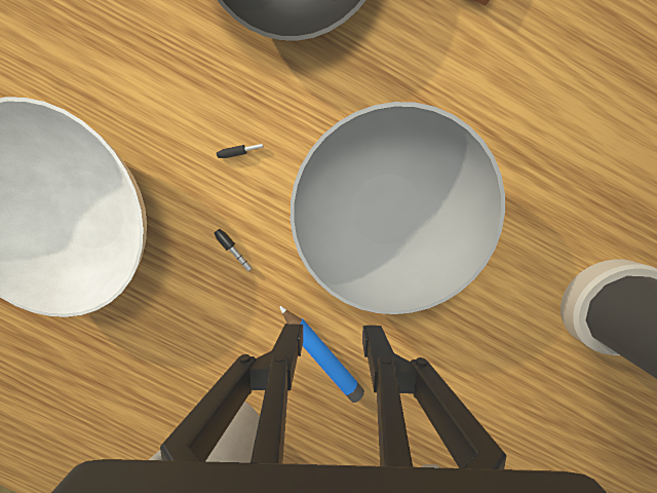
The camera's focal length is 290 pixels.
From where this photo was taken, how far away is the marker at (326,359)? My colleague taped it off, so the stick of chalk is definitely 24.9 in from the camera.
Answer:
approximately 11.9 in
